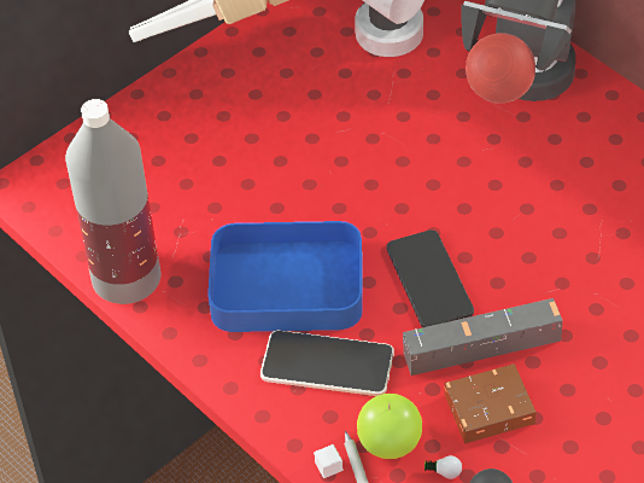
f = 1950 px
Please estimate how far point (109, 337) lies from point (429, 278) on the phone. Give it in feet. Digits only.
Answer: 2.4
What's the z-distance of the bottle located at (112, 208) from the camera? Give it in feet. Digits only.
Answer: 7.6
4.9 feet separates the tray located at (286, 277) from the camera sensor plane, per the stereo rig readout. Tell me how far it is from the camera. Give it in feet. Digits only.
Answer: 4.9
